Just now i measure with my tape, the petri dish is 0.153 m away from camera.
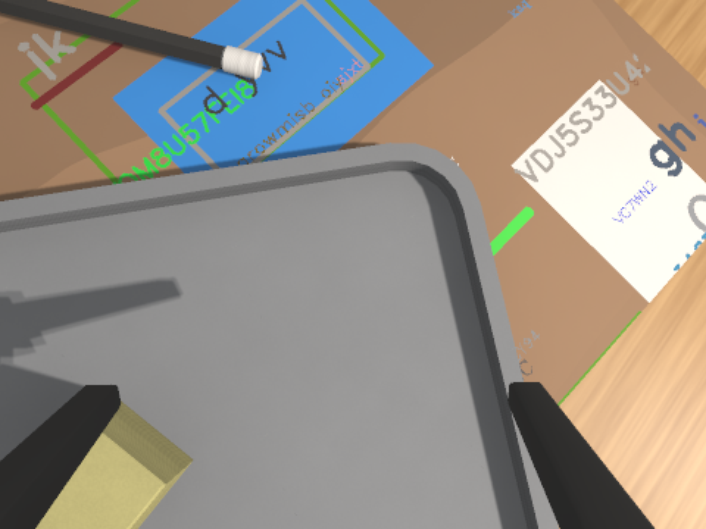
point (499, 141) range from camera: 0.212 m
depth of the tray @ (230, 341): 0.187 m
